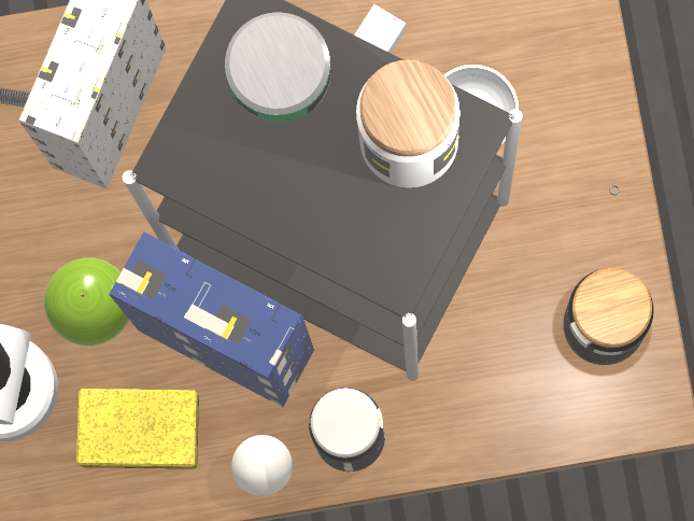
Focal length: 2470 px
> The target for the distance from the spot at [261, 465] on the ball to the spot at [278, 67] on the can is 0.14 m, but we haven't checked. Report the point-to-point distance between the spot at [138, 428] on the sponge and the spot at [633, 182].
0.53 m
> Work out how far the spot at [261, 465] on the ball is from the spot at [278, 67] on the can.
0.44 m
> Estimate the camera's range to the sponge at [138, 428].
2.32 m
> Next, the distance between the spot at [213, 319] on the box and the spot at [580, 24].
0.51 m
